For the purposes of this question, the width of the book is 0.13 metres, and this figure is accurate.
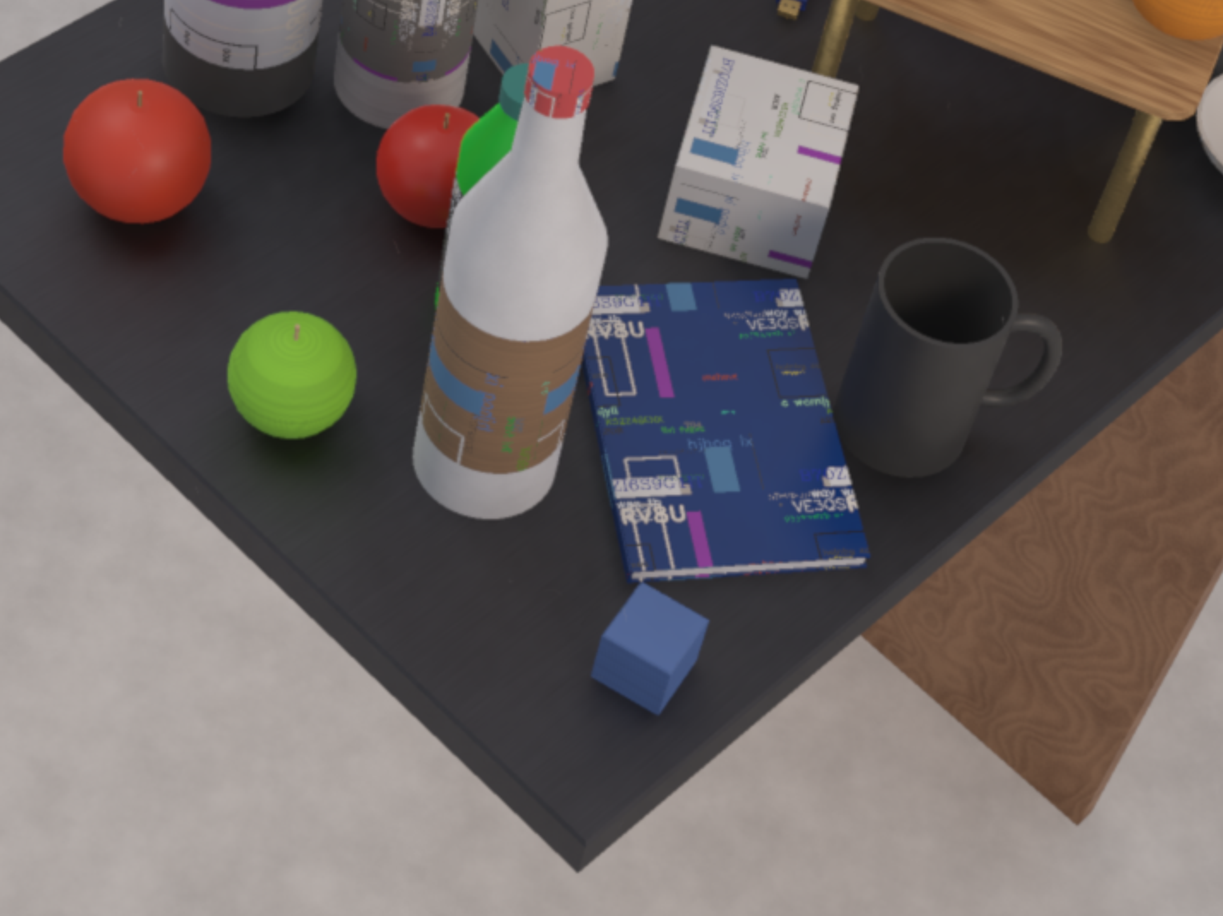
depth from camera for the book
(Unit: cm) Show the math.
Real size ≈ 13.0 cm, as given
Opposite edges: (602, 453), (830, 406)
Apparent size = sqrt((830 - 602)^2 + (453 - 406)^2) = 233 px
Focal length ≈ 2950 px
Distance from the camera = focal length * real size / apparent size = 2950 * 13.0 / 233 = 164.6 cm
